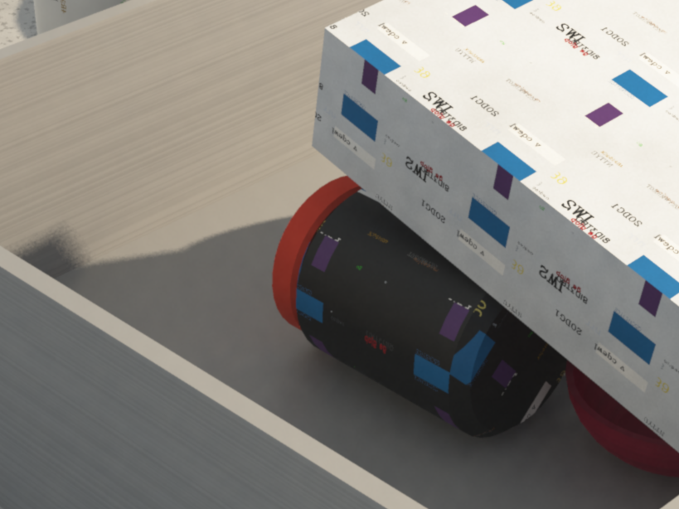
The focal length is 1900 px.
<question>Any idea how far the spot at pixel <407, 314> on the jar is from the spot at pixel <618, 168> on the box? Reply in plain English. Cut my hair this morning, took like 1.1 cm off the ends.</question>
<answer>The spot at pixel <407, 314> on the jar and the spot at pixel <618, 168> on the box are 10.7 cm apart.</answer>
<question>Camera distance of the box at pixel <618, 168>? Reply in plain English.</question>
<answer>Measured from the camera, the box at pixel <618, 168> is 69 cm away.</answer>
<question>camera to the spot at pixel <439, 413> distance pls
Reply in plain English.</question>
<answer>The spot at pixel <439, 413> sits 75.2 cm from the camera.</answer>
